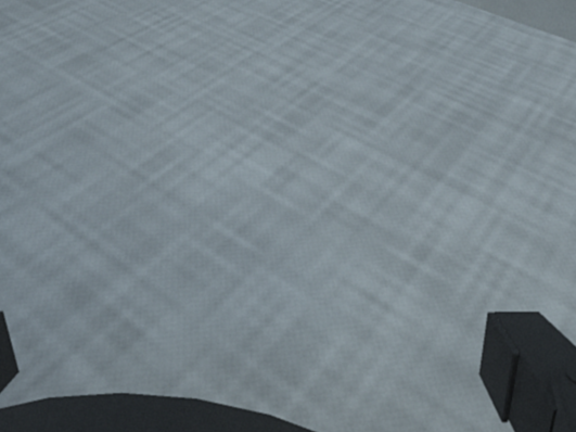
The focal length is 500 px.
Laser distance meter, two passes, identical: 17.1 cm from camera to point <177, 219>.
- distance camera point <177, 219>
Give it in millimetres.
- 171mm
